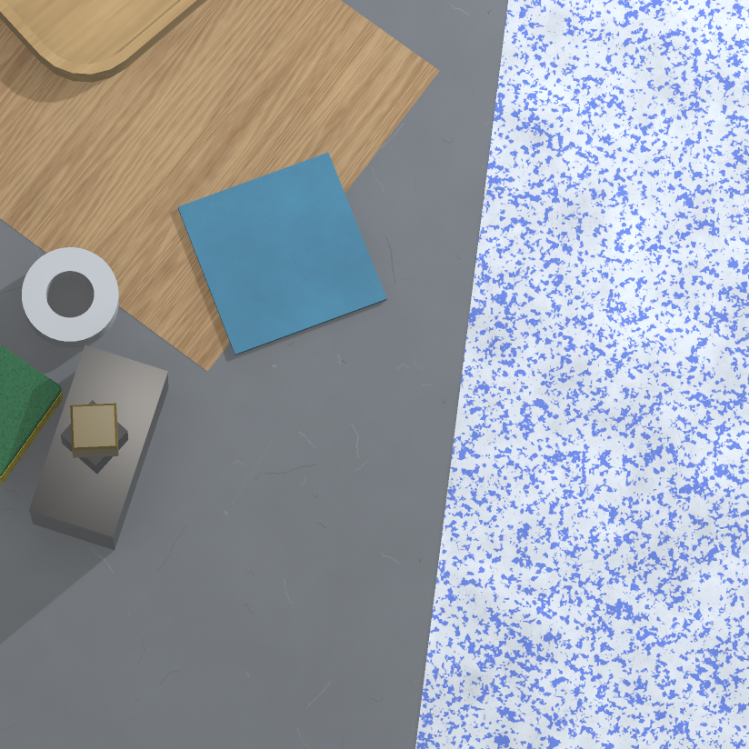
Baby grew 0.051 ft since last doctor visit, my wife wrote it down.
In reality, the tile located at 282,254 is 0.4 ft wide.
